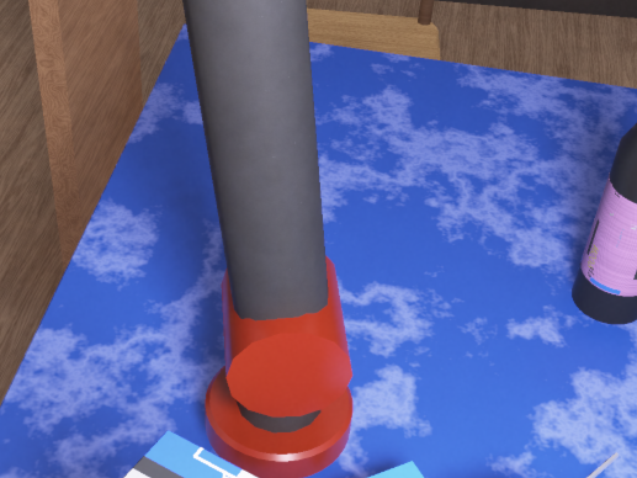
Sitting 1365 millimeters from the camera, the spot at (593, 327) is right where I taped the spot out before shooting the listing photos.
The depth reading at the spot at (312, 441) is 1135 millimeters.
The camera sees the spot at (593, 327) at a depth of 1365 millimeters.
